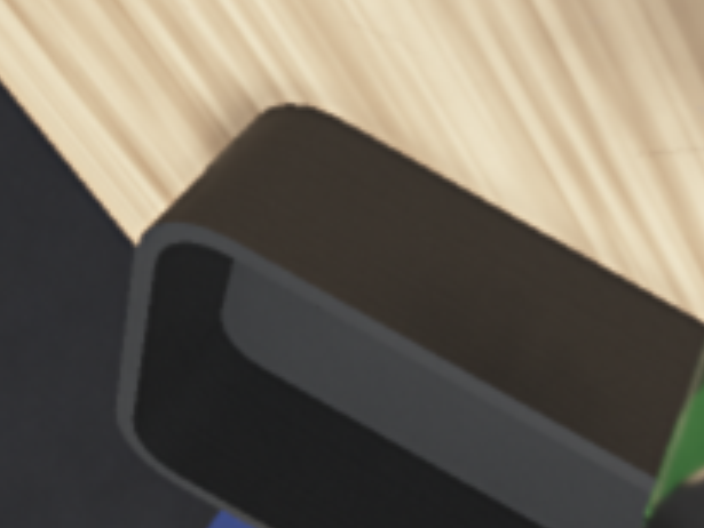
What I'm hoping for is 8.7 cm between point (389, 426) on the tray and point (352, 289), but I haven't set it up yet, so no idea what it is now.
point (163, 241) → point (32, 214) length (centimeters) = 41.2
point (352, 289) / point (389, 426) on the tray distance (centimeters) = 11.7
